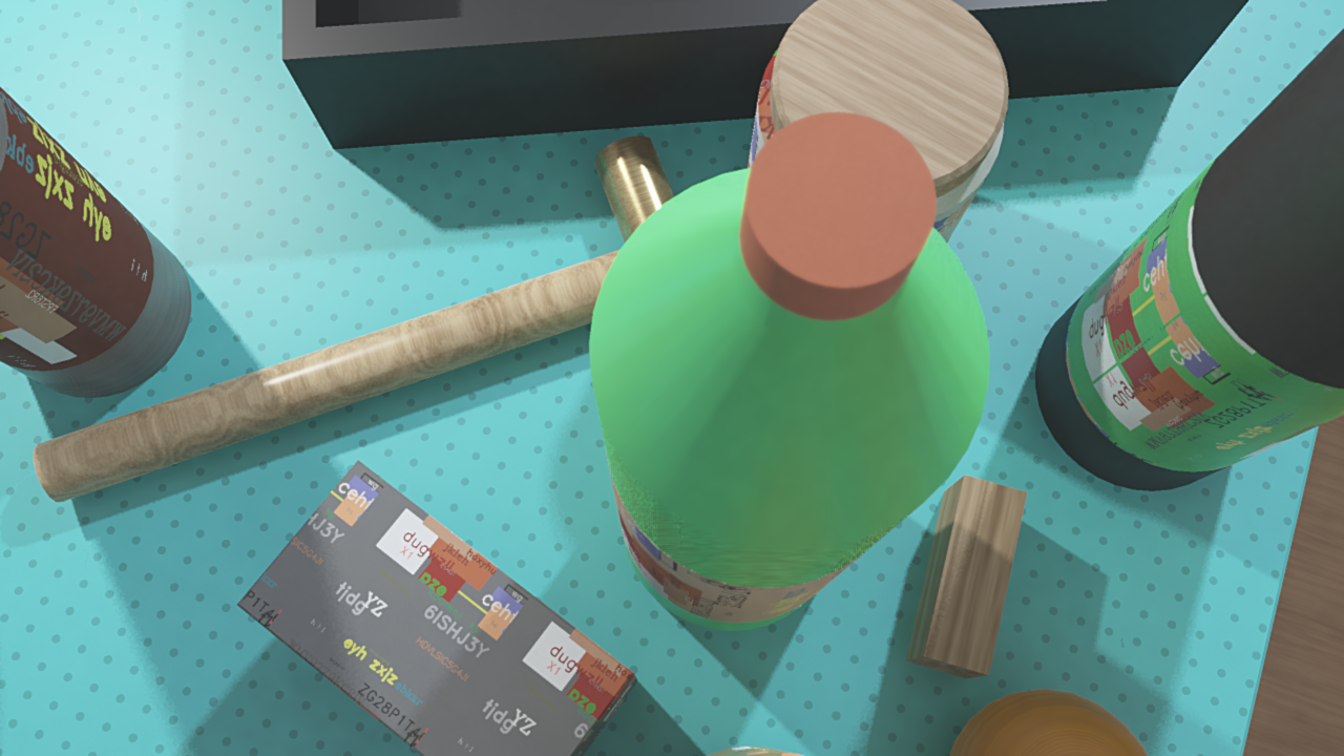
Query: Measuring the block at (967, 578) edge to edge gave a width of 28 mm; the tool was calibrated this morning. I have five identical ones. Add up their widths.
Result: 140 mm.
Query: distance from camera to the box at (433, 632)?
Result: 365 mm.
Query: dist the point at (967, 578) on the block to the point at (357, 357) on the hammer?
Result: 228 mm.
